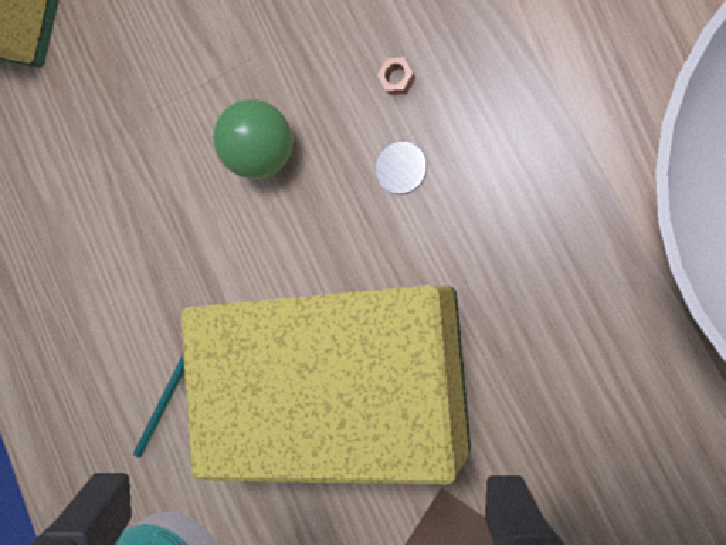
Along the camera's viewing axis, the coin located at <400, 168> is 25 cm out.
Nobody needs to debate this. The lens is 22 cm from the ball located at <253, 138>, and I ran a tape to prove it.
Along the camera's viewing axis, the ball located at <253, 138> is 22 cm out.
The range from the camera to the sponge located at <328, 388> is 20 cm.
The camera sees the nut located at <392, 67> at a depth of 23 cm.
